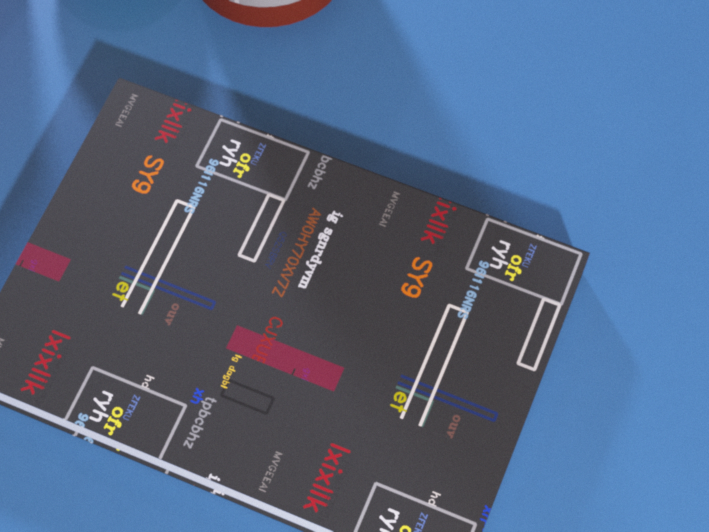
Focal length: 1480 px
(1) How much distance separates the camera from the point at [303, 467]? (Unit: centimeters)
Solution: 51 cm
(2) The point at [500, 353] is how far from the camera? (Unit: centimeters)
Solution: 52.7 cm
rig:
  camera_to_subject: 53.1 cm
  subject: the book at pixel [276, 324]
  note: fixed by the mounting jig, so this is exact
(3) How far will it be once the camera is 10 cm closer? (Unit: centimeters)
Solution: 43.1 cm
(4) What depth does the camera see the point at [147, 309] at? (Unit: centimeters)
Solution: 53.3 cm
